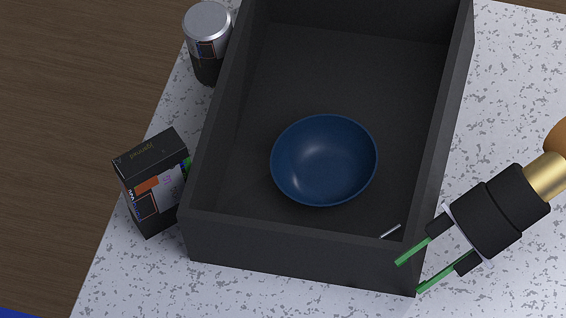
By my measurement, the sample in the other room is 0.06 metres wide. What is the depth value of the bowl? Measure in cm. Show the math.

Actual size: about 13.7 cm
Edges: (287, 197), (360, 124)
Size in pixels = sqrt((360 - 287)^2 + (197 - 124)^2) = 103 px
Focal length: about 1910 px
Distance = focal length * actual size / size in pixels = 1910 * 13.7 / 103 = 254.0 cm
